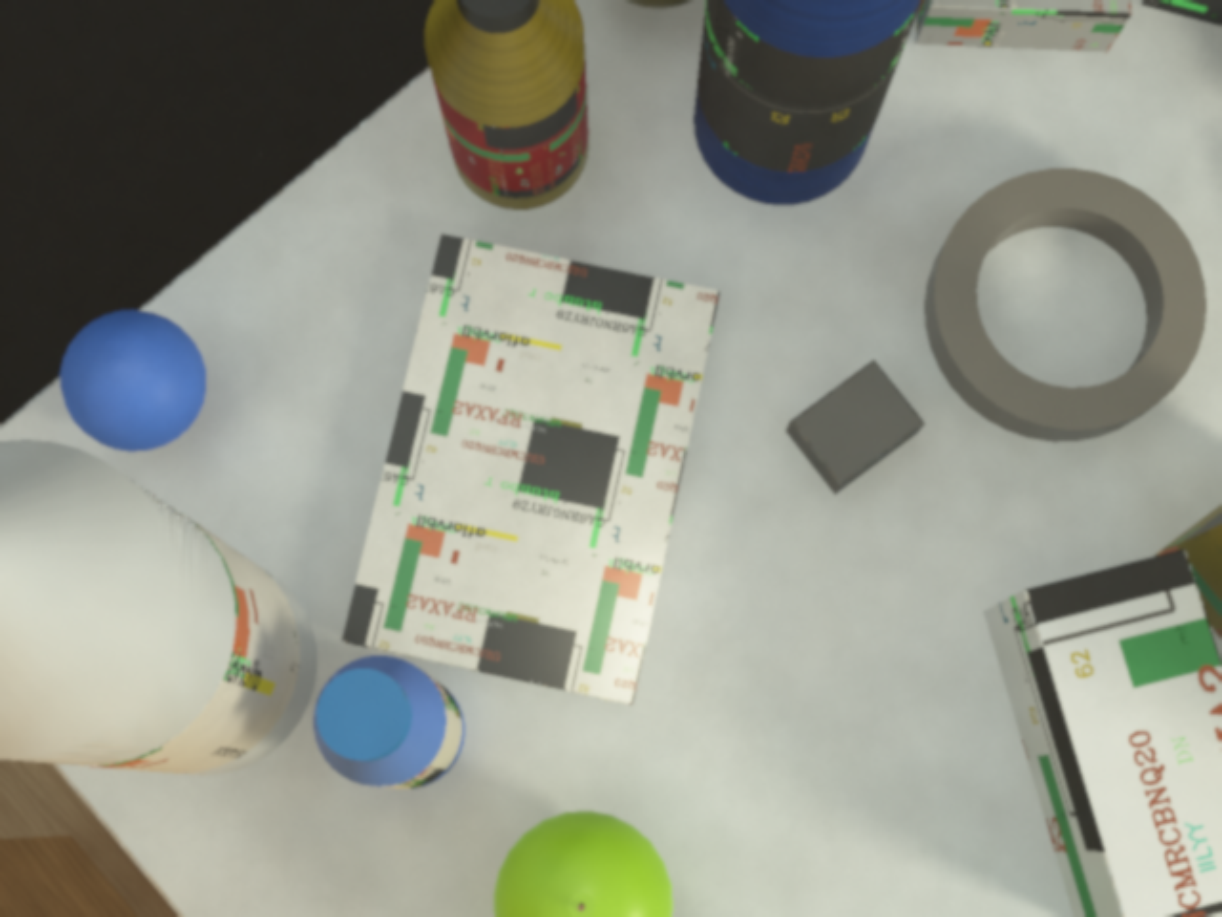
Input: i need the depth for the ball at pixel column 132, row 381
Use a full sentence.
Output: Seen from the camera, the ball at pixel column 132, row 381 lies at a depth of 67.5 centimetres.
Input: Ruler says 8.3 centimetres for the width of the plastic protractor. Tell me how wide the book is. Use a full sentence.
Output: Measured across, the book comes to 11.9 centimetres.
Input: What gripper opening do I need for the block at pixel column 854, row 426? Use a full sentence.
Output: In reality, the block at pixel column 854, row 426 is 4.6 centimetres wide.
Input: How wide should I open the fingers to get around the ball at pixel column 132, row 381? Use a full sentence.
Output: The ball at pixel column 132, row 381 measures 5.4 centimetres across.
